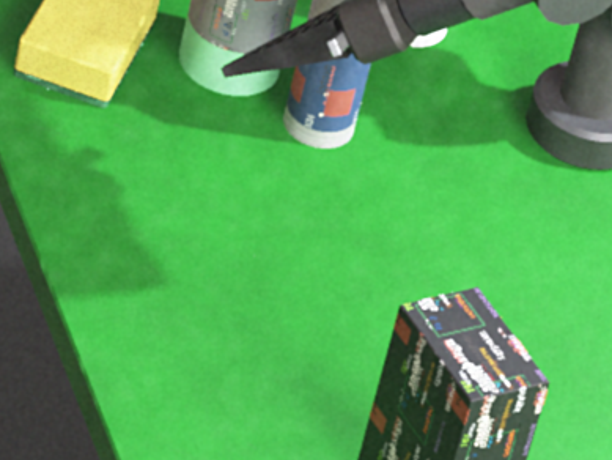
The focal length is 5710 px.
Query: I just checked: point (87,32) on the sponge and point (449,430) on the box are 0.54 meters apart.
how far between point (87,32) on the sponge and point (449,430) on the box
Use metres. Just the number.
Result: 0.54
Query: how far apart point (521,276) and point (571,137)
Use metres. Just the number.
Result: 0.14
